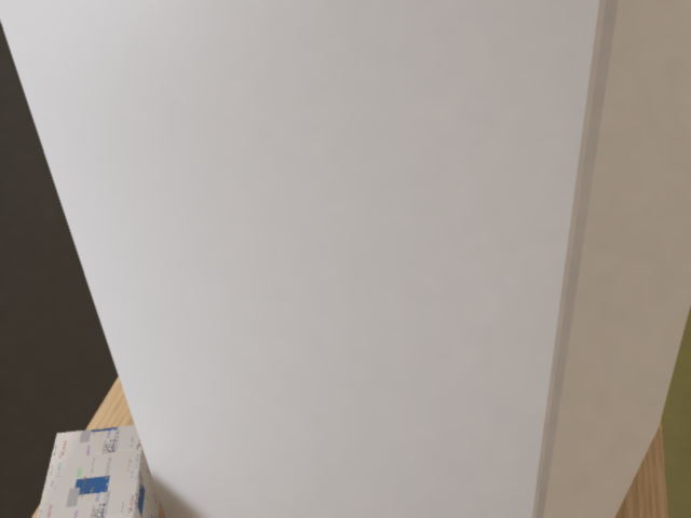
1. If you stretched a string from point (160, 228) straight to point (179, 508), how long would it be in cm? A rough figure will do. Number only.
30
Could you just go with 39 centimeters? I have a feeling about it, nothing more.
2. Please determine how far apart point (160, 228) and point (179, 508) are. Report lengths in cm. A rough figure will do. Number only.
30
